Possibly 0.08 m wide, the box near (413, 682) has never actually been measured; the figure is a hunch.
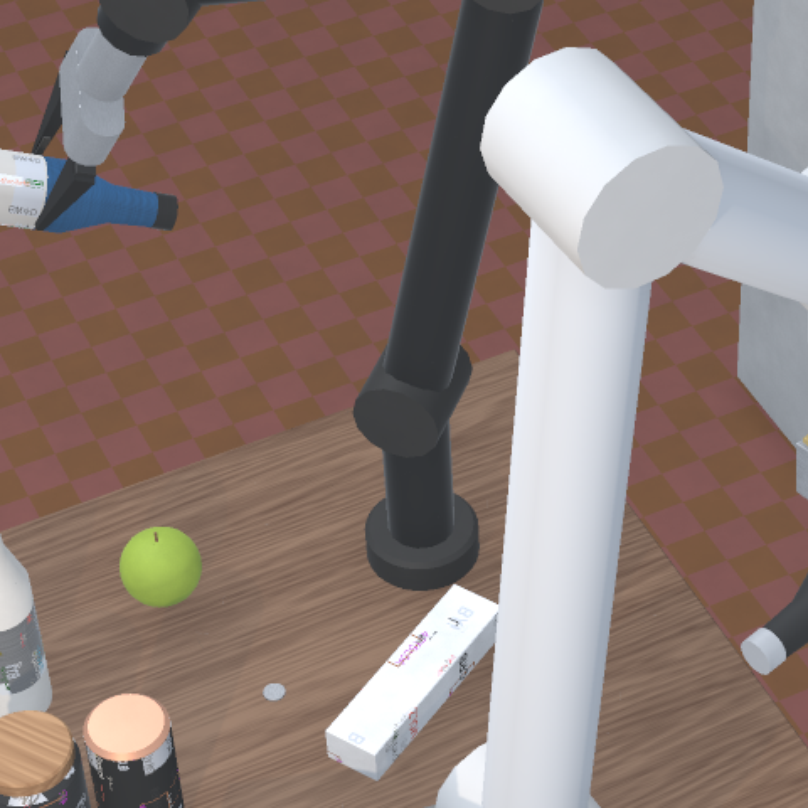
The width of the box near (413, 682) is 0.05 m.
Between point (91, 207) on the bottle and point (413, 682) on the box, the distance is 0.46 m.
